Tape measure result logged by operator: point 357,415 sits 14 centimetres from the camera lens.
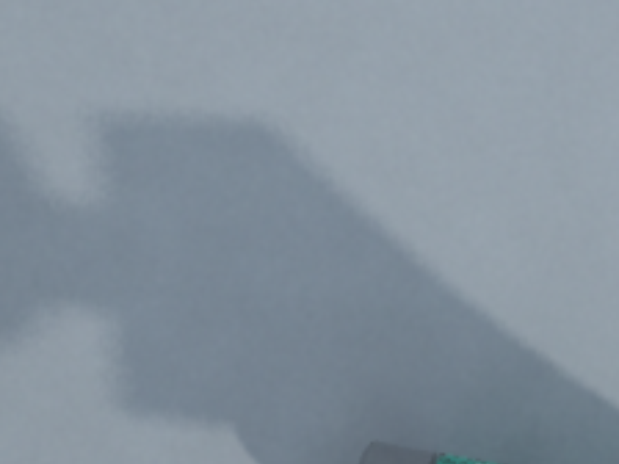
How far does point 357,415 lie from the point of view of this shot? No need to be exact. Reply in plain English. Along the camera's viewing axis, point 357,415 is 14 centimetres out.
